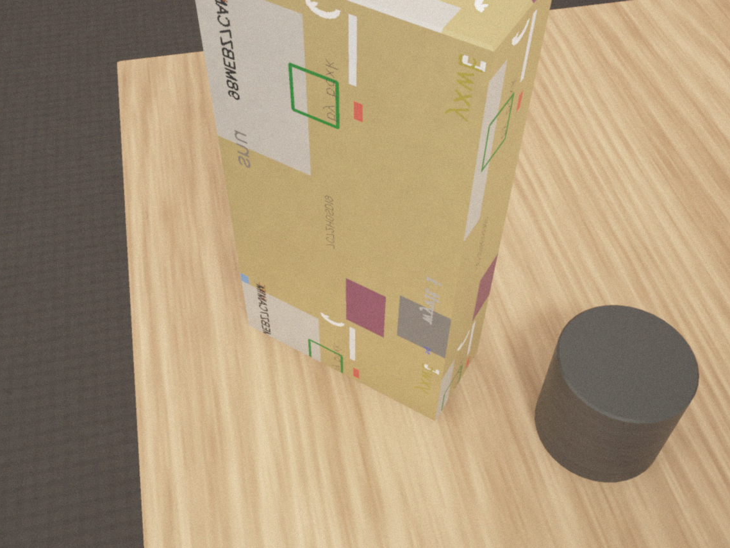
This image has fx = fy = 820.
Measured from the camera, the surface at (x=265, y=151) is 25.1 cm away.
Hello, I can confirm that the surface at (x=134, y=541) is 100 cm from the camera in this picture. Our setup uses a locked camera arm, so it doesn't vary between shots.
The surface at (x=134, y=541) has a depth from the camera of 100 cm.
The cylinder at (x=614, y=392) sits 25.6 cm from the camera.
